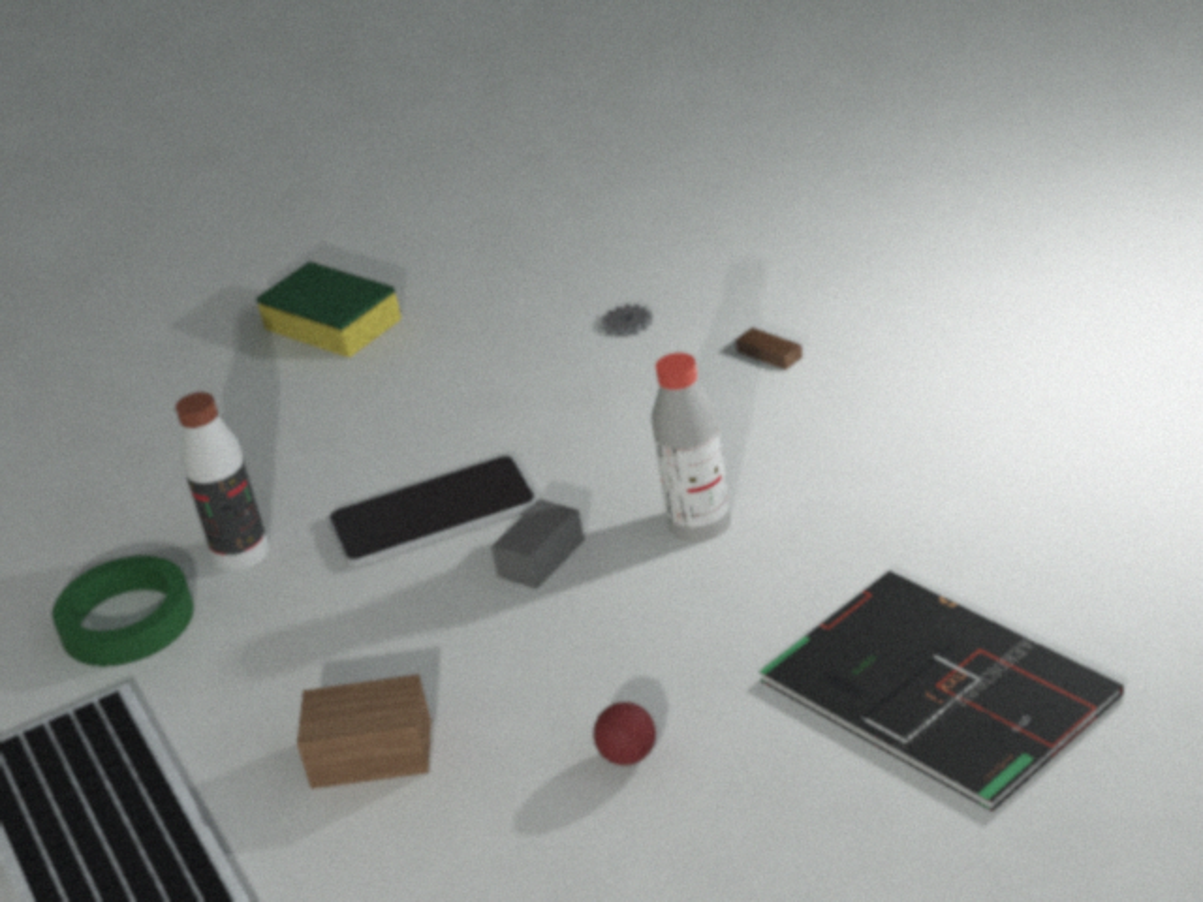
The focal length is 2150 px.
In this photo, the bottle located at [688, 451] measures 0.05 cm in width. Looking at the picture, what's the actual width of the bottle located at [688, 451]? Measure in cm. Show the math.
0.05 cm can't be right, so I'll go by the picture.
Distance ≈ 159.5 cm
Edges: (657, 451), (719, 442)
Size in the image = √((719 - 657)² + (451 - 442)²) = 63 px
Actual size = distance · size in the image / focal length = 159.5 · 63 / 2150 = 4.7 cm
